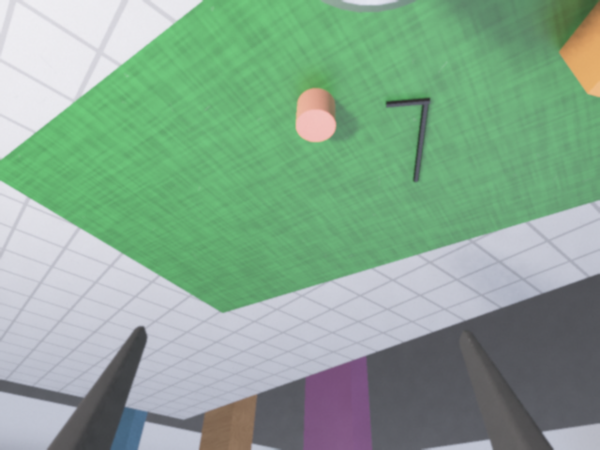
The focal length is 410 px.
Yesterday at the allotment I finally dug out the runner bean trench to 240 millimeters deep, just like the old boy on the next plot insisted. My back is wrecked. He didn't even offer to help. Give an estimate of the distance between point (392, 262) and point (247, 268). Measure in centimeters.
16.3
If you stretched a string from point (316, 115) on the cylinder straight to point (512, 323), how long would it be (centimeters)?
234.1
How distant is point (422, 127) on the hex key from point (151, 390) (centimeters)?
80.3
